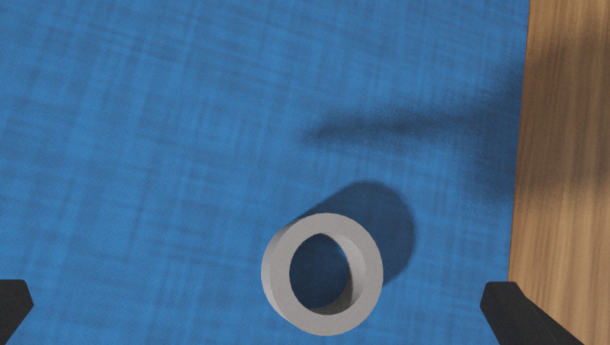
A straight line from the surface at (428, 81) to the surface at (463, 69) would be 2.4 centimeters long.
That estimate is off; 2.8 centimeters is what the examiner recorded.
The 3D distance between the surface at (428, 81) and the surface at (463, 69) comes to 2.8 centimeters.
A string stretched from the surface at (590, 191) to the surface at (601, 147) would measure 3.4 centimeters.
